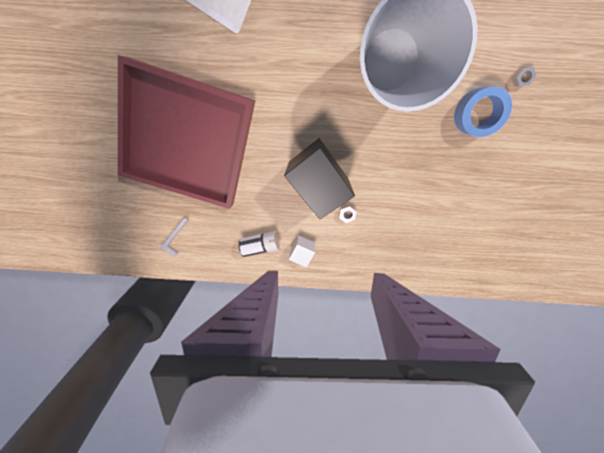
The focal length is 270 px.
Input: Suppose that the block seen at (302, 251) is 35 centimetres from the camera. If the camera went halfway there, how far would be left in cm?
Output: It works out to 17.5 centimetres.
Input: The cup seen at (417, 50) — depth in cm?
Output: The camera is 26.5 centimetres from the cup seen at (417, 50).
